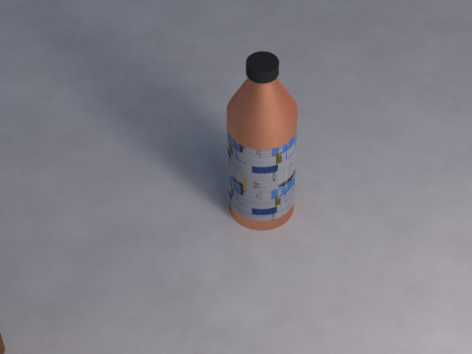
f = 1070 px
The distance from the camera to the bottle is 100.5 cm.
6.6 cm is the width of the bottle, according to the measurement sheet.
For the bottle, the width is 6.6 cm.
